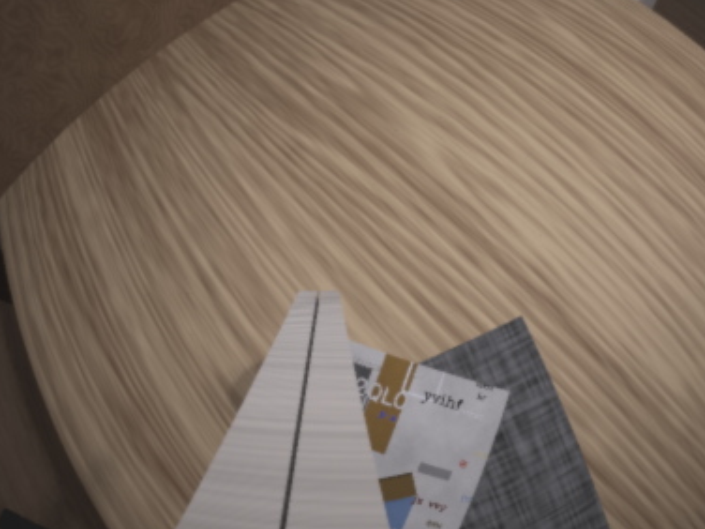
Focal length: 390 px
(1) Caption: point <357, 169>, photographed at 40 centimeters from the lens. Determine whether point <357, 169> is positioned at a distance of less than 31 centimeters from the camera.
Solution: no
